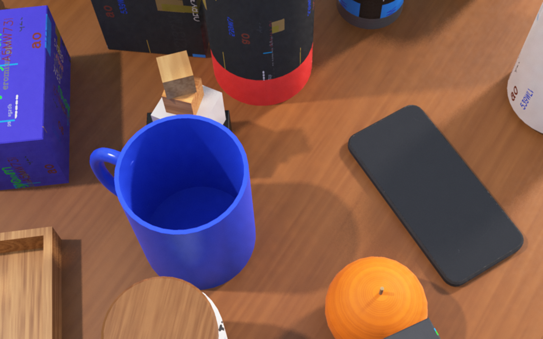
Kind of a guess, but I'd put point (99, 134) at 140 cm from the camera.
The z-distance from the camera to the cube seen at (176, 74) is 54.1 cm.
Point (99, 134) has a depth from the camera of 66.2 cm.
